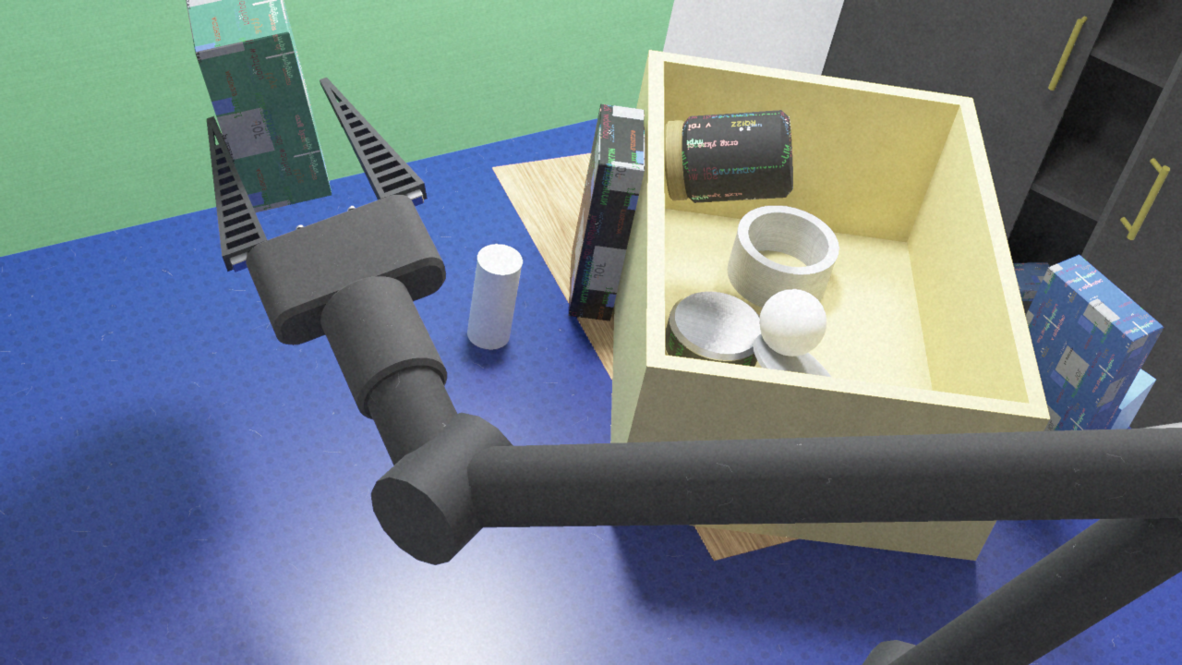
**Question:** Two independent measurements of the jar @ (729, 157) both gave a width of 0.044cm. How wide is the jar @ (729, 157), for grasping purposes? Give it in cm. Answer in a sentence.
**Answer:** 0.044cm can't be right. It looks like about 7.2cm.

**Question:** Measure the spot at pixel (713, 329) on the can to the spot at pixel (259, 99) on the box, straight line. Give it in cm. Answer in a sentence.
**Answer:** It's about 49.2cm.

